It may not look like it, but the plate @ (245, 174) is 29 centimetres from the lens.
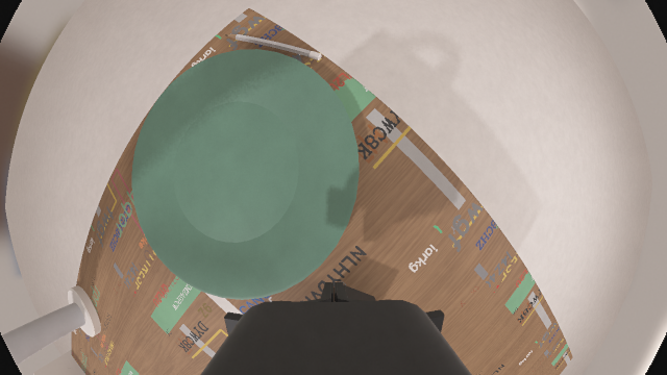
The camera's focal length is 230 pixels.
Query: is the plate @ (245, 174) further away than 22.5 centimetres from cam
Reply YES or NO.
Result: YES
